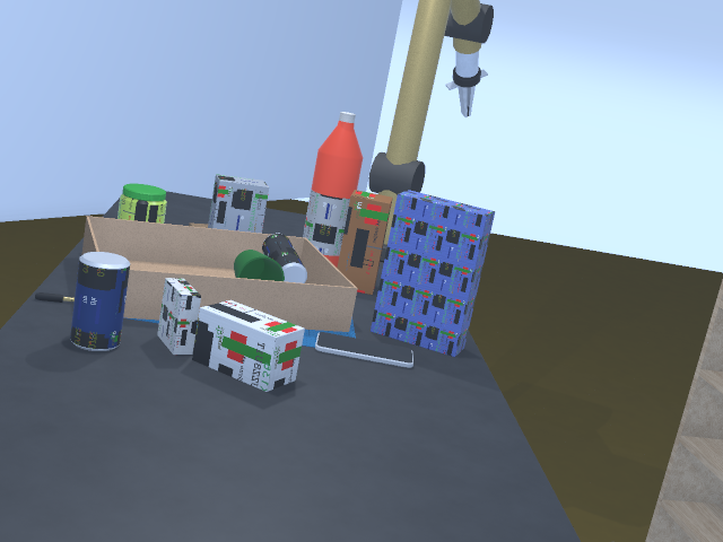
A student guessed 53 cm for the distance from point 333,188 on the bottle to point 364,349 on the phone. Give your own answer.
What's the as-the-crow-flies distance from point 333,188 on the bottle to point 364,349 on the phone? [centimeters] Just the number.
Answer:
45.6
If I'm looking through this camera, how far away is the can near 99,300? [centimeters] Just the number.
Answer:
126.1
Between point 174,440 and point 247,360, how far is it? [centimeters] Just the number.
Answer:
21.2
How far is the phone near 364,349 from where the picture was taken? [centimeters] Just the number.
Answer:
146.5
